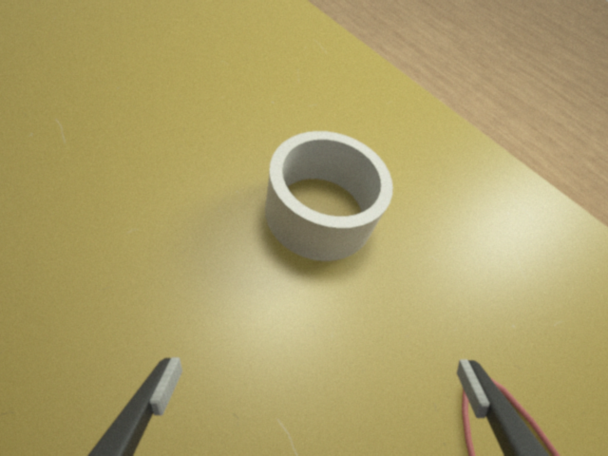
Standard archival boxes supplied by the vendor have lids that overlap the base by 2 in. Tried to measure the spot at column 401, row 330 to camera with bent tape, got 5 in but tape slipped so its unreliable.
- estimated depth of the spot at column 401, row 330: 10 in.
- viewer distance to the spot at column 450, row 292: 11 in.
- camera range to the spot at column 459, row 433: 9 in.
